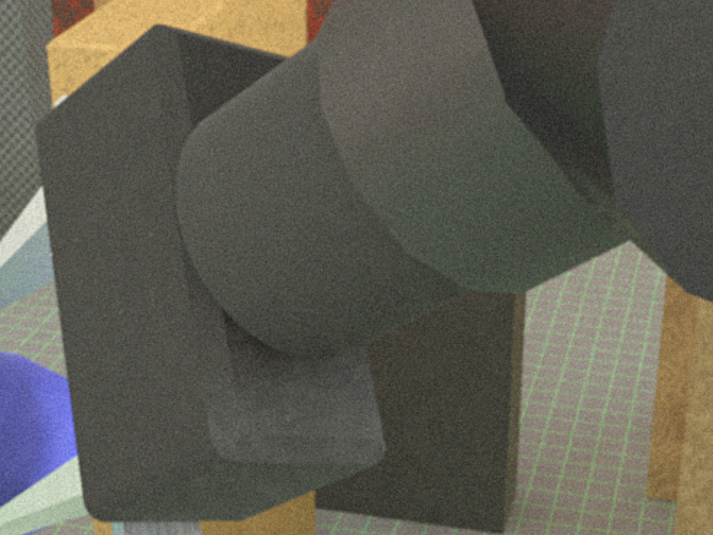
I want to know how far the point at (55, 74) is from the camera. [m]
1.293
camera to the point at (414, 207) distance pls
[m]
0.288
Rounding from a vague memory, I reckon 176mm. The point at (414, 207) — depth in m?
0.288
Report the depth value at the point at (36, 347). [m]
2.505
